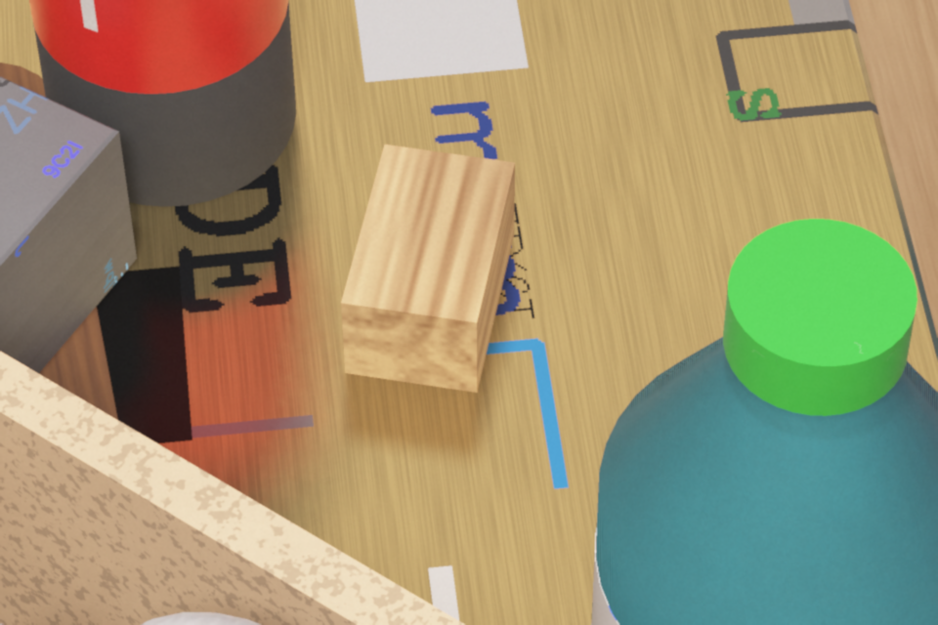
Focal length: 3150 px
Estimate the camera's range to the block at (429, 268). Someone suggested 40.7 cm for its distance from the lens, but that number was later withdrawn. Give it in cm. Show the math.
Physical span ≈ 5.4 cm
Opposite edges: (401, 380), (454, 154)
Span in the image = √((454 - 401)² + (380 - 154)²) = 232 px
Distance from the camera = focal length × physical span / span in the image = 3150 × 5.4 / 232 = 73.3 cm
